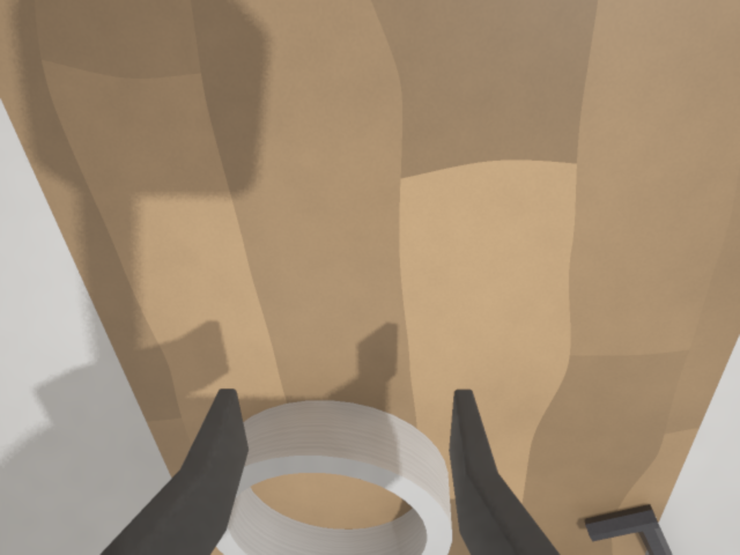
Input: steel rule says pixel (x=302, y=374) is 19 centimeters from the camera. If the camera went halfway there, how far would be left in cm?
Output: 9.5 centimeters
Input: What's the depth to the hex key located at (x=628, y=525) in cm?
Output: ~21.8 centimeters
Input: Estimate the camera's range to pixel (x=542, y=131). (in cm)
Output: ~13.5 centimeters
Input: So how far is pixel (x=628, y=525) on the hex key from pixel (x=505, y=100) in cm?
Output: ~18.5 centimeters
